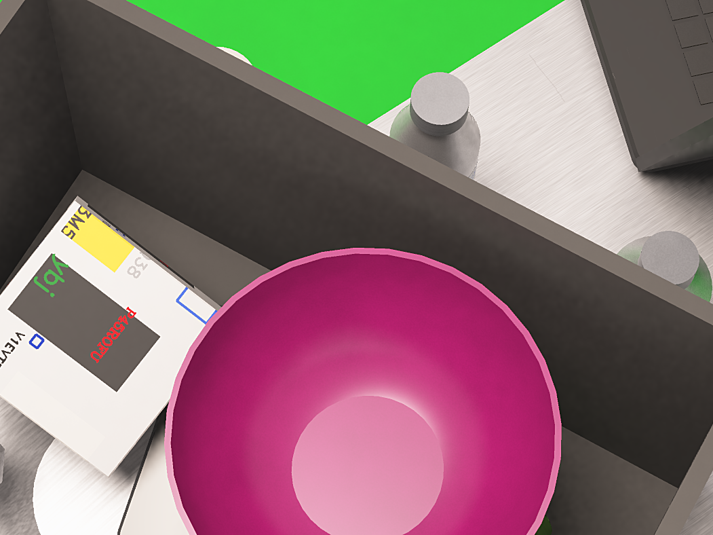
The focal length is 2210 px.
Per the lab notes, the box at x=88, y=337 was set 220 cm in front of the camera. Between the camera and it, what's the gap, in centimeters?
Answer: 220
